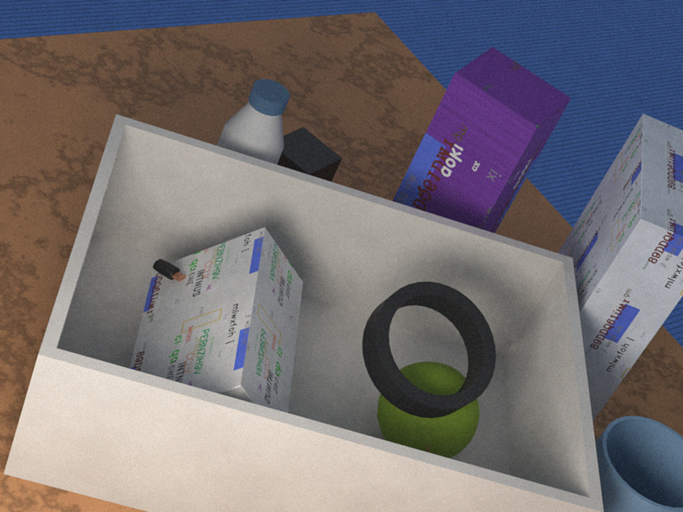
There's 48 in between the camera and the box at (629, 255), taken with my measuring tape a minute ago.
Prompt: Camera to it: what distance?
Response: 48 in

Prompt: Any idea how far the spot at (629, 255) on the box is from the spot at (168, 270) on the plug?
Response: 16.5 in

